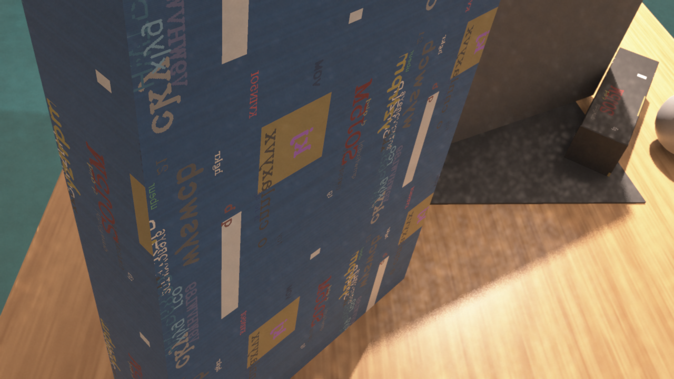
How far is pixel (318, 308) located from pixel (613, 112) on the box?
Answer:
37.8 centimeters
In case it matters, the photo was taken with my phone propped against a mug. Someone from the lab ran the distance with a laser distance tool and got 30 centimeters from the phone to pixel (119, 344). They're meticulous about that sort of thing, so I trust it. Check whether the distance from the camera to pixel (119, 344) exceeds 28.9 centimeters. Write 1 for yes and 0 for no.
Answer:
1
